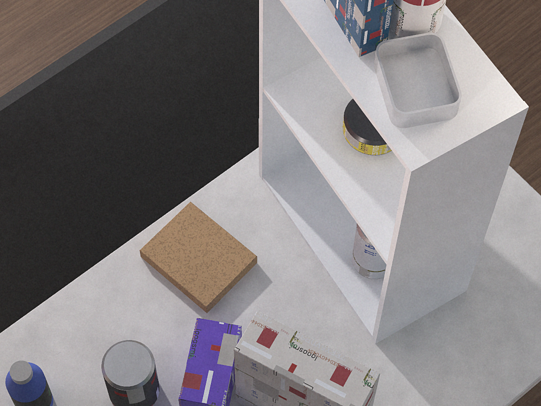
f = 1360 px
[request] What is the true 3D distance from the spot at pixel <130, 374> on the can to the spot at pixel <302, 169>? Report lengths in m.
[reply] about 0.46 m
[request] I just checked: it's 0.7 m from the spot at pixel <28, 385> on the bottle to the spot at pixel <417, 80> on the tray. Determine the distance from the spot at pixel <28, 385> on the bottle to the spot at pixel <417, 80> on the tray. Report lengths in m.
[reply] 0.7 m
